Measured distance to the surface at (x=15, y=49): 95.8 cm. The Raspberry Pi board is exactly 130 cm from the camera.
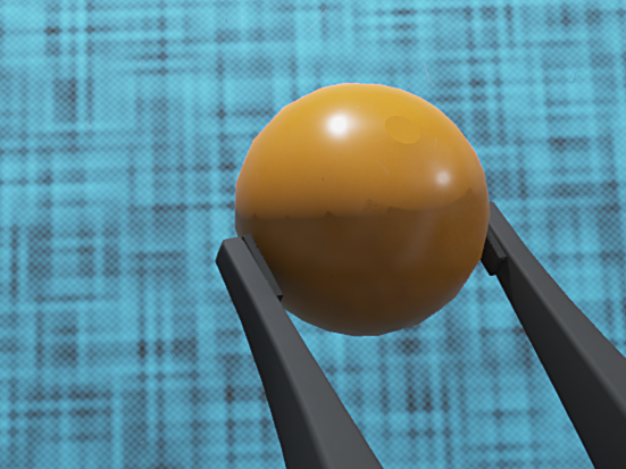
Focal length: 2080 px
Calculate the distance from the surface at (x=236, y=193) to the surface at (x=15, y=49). Approximately 30.5 cm
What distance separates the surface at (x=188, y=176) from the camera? Approximately 93.7 cm
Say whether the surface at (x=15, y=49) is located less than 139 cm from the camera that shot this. Yes
